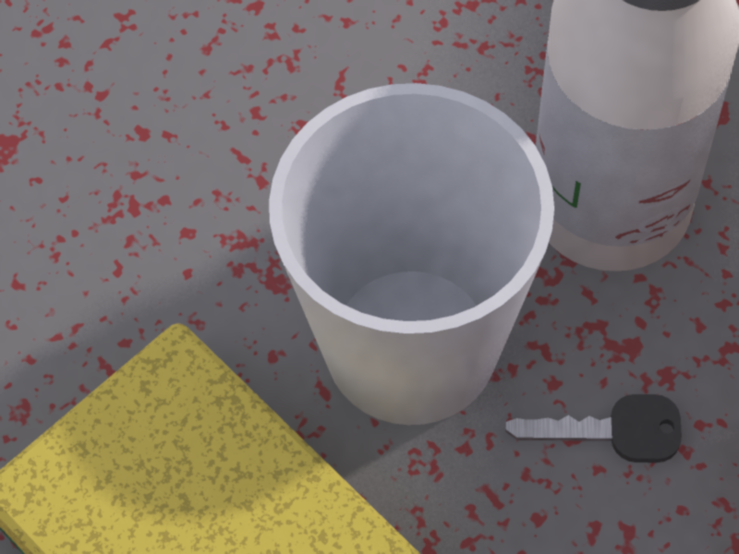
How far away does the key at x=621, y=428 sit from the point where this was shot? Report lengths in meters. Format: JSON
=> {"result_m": 0.508}
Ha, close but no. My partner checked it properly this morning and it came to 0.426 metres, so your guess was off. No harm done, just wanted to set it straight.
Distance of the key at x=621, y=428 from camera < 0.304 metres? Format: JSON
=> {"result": false}
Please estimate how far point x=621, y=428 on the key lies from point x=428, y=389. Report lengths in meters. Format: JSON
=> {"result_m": 0.05}
